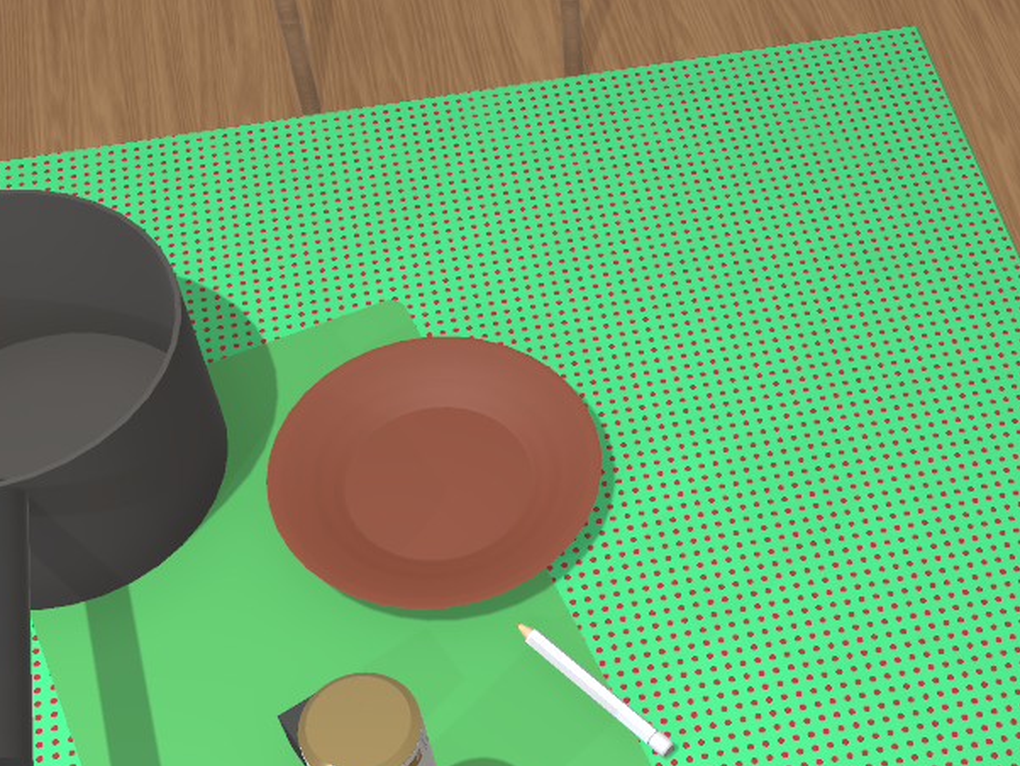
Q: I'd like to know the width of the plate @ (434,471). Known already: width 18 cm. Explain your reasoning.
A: Physical span = 18.0 cm (your figure)
No estimate is needed, so the answer is 18.0 cm.
